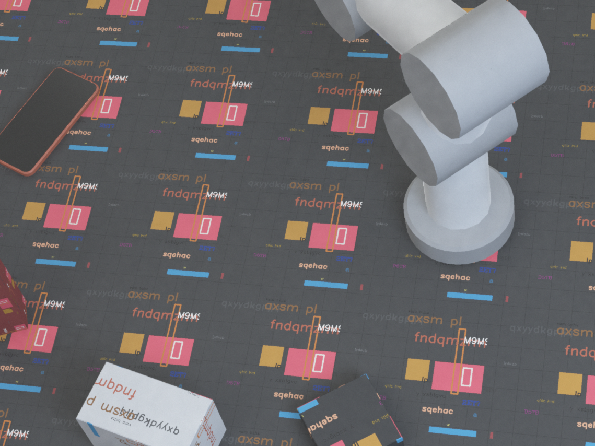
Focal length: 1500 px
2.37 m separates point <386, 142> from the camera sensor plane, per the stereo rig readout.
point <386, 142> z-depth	2.37 m
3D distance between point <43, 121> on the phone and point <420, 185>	0.65 m
